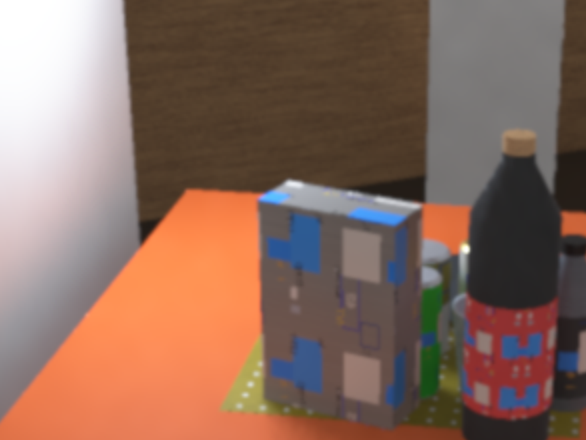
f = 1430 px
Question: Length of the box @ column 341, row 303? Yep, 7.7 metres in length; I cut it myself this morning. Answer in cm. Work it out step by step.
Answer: 7.7 metres can't be right, so I'll go by the picture.
Depth ≈ 142.8 cm
Opposite edges: (335, 414), (340, 190)
Size in the image = √((340 - 335)² + (414 - 190)²) = 224 px
Real size = depth × size in the image / focal length = 142.8 × 224 / 1430 = 22.4 cm
